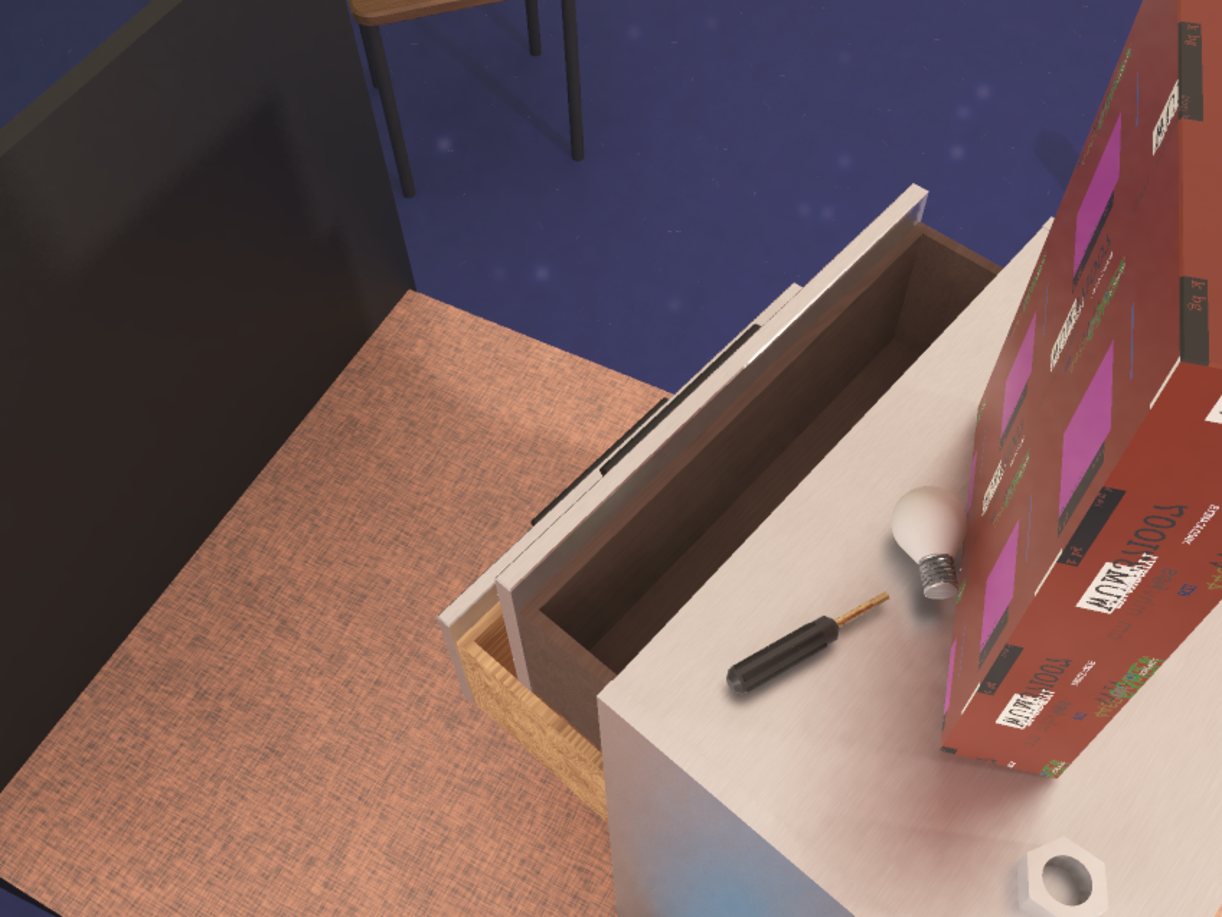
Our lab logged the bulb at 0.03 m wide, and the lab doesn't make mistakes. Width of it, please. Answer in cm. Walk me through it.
Physical size = 3.0 cm, as given
There's nothing to calculate: the width is 3.0 cm.
